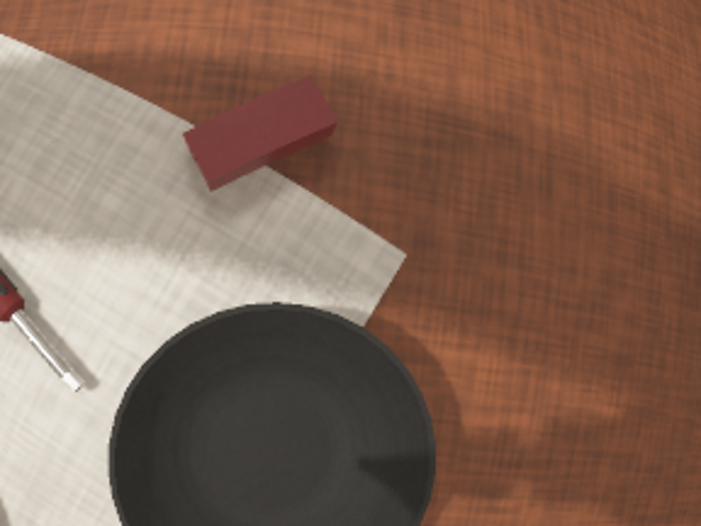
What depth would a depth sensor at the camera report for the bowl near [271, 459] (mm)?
259 mm
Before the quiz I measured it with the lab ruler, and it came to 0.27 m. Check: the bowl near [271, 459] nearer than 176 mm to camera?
no
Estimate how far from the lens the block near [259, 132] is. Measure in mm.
267 mm
